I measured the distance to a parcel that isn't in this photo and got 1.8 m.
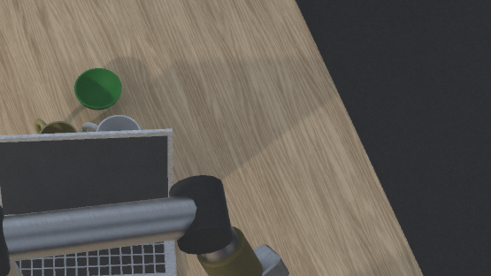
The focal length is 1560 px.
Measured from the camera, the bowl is 2.82 m away.
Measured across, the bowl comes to 0.08 m.
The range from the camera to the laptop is 2.64 m.
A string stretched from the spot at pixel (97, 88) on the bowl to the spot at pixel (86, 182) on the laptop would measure 0.25 m.
